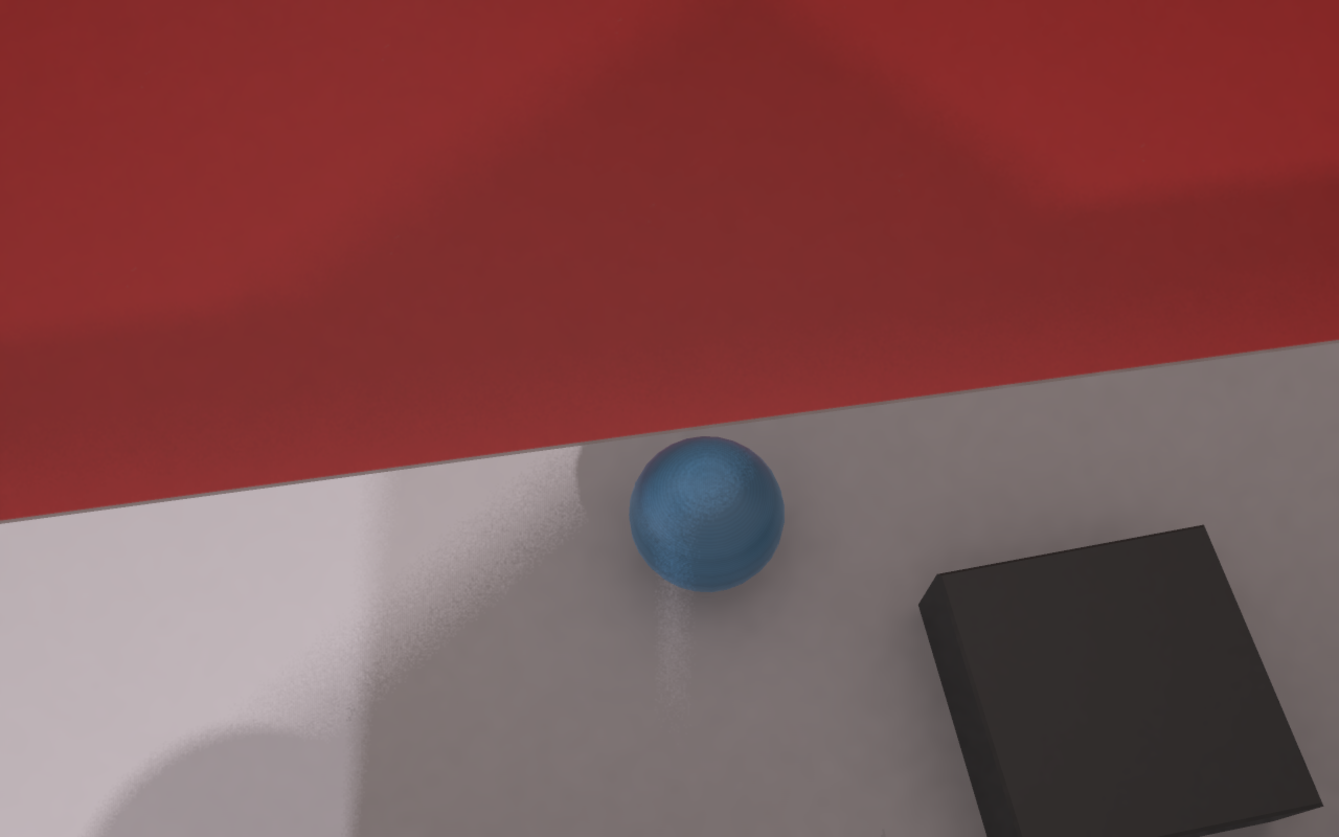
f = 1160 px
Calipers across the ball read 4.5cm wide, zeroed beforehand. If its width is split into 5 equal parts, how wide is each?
0.9cm.
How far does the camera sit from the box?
Approx. 31.6cm.
